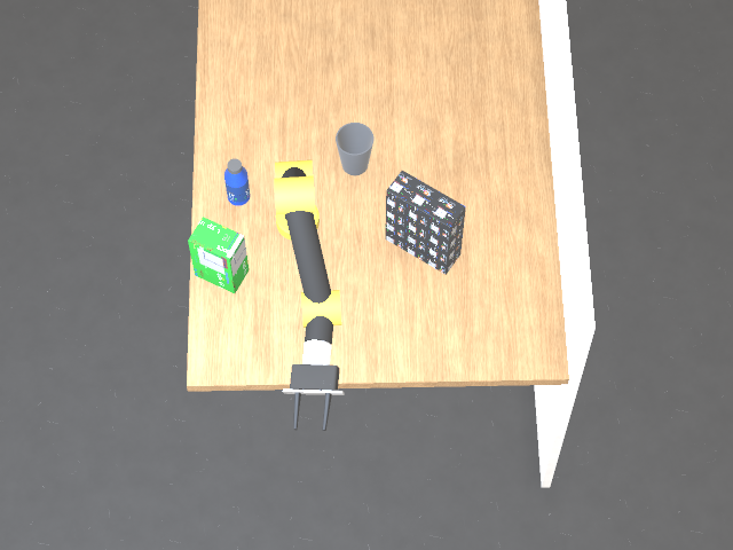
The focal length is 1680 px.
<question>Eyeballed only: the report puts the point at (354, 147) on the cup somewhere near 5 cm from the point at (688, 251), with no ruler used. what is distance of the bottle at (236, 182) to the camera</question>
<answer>347 cm.</answer>
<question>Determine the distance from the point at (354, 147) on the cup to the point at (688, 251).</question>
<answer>105 cm.</answer>
